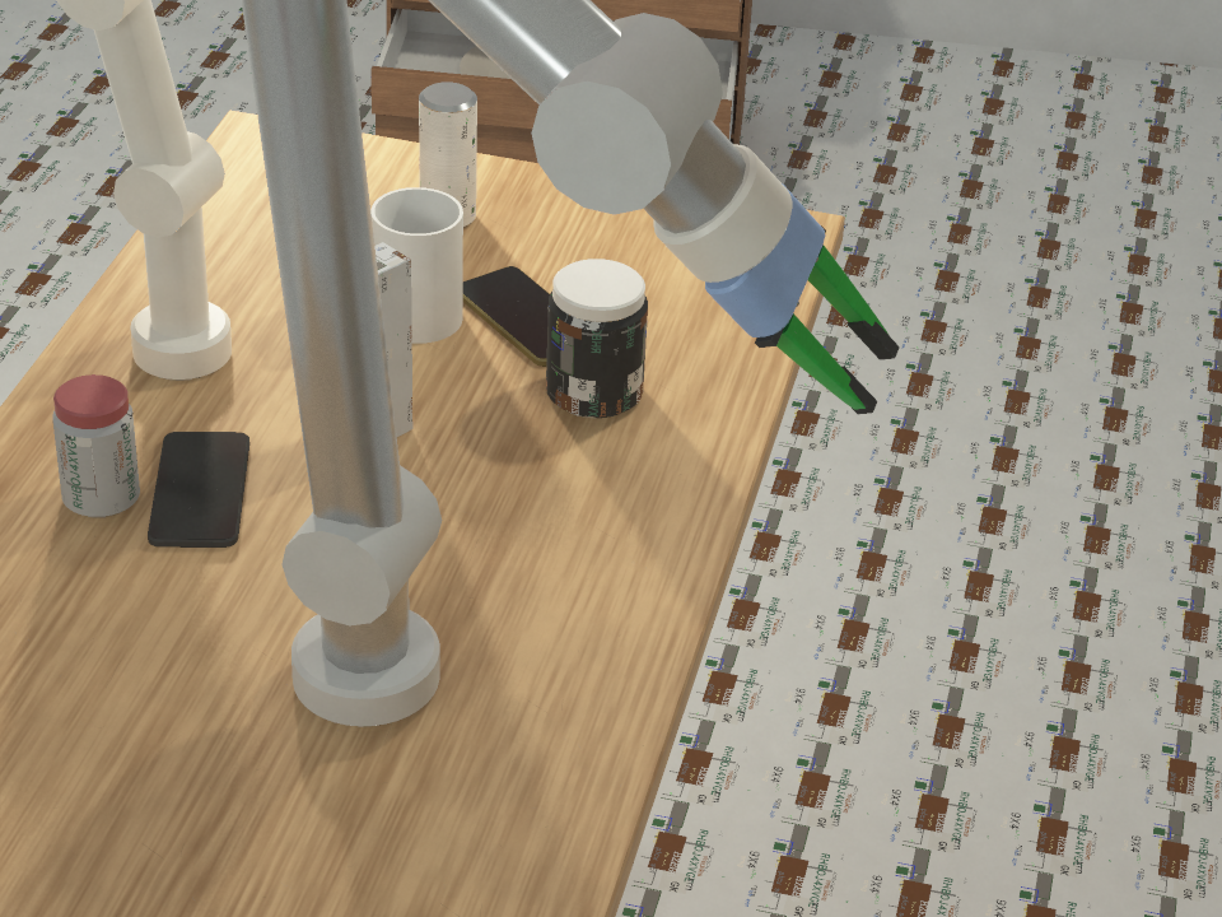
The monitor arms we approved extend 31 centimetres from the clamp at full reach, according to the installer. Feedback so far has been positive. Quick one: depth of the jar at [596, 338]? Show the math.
Physical size ≈ 8.3 cm
Edges: (547, 336), (646, 339)
Size in the image = √((646 - 547)² + (339 - 336)²) = 99 px
Focal length ≈ 2530 px
Distance from the camera = focal length · physical size / size in the image = 2530 · 8.3 / 99 = 212.1 cm
